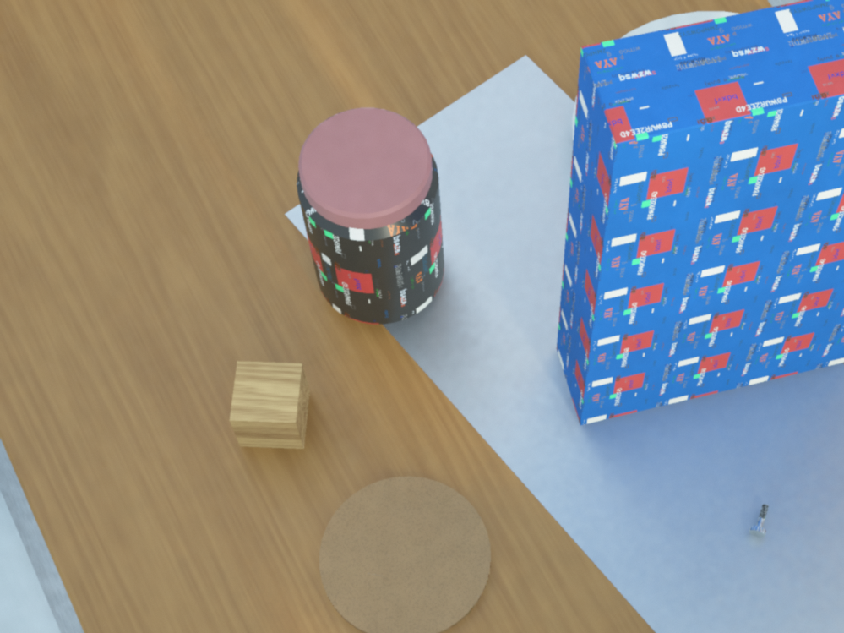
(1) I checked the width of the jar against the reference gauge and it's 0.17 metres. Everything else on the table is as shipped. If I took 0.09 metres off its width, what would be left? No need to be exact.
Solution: 0.08 metres
